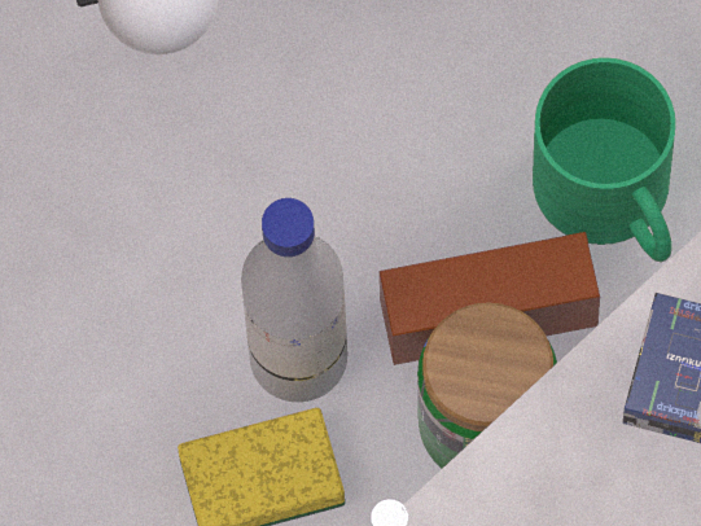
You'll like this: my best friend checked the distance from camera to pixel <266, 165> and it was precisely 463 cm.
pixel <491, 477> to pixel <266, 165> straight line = 53 cm.
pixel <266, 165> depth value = 463 cm.
